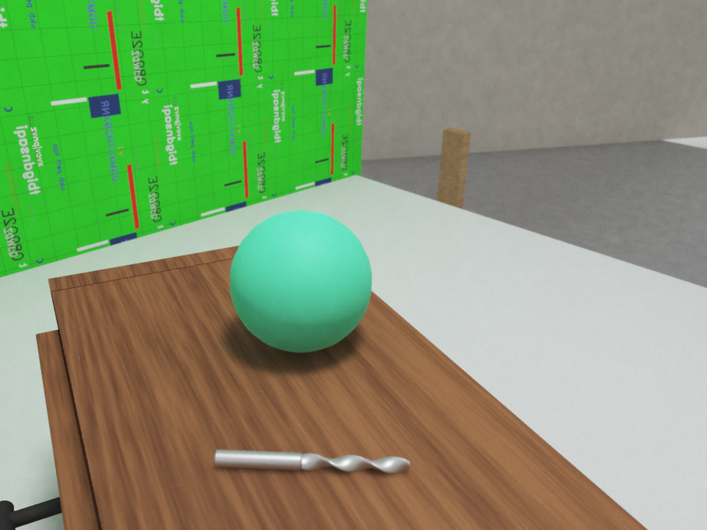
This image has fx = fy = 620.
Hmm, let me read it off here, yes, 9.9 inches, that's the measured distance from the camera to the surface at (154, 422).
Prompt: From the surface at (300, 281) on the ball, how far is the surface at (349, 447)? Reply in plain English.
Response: The vector from the surface at (300, 281) on the ball to the surface at (349, 447) has a length of 2.7 inches.

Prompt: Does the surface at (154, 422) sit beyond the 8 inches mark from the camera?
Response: yes

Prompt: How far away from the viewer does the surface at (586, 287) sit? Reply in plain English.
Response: The surface at (586, 287) is at a depth of 28.8 inches.

